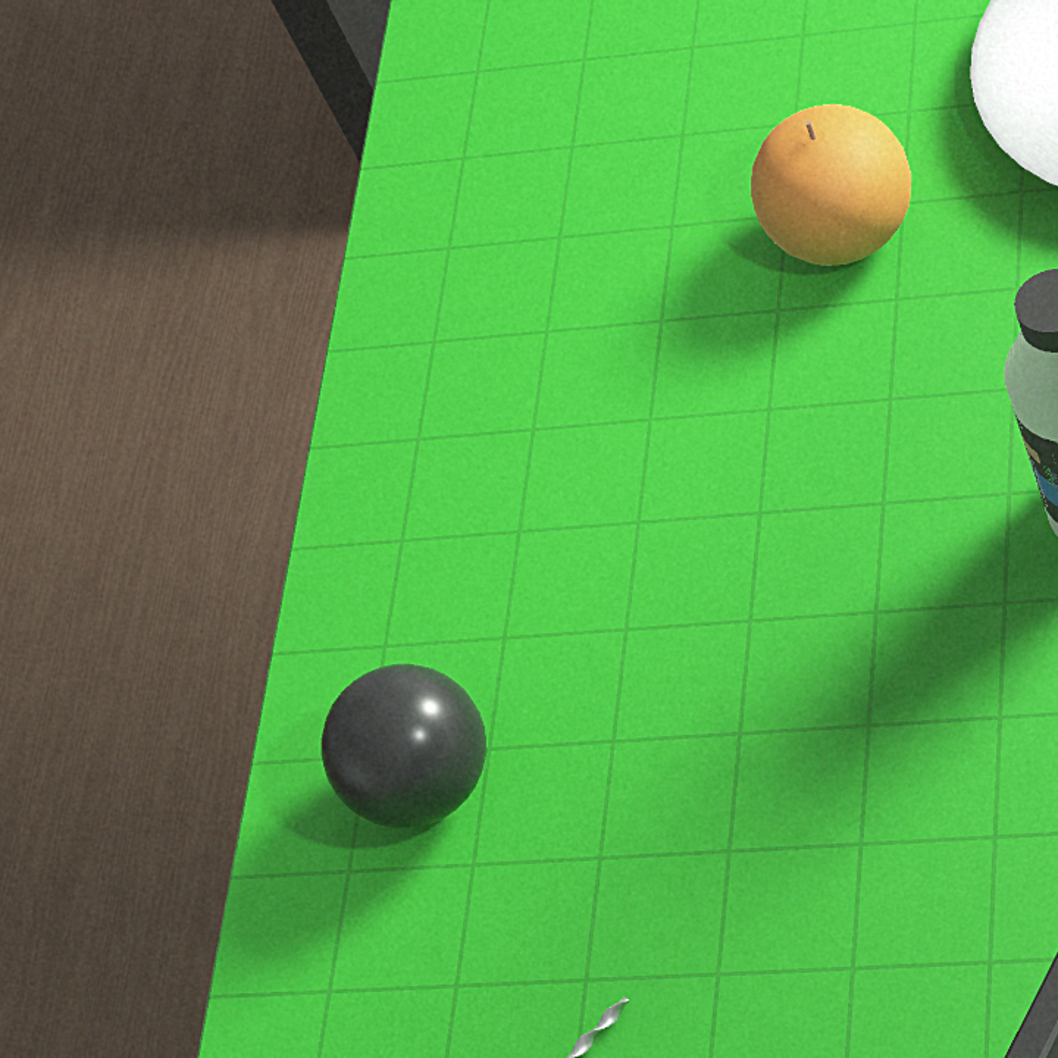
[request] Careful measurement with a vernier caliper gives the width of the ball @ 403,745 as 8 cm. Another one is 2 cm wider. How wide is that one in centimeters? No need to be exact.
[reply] 10 cm
